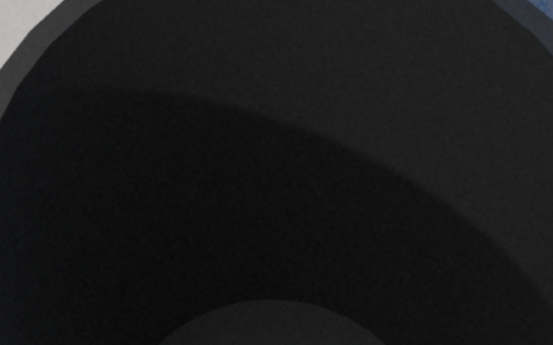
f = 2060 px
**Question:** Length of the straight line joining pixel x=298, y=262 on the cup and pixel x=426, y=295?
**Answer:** My estimate is 23 mm.

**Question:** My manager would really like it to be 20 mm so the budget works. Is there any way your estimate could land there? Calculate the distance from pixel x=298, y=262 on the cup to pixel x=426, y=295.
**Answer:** Somewhere around 23 mm.

